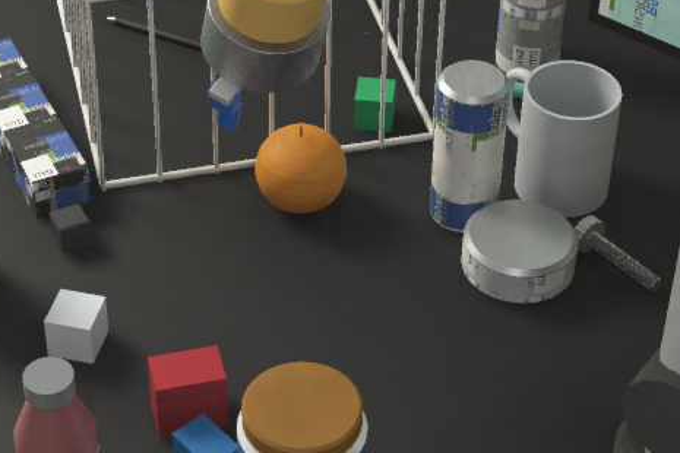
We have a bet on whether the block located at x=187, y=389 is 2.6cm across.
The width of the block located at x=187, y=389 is 5.1cm.
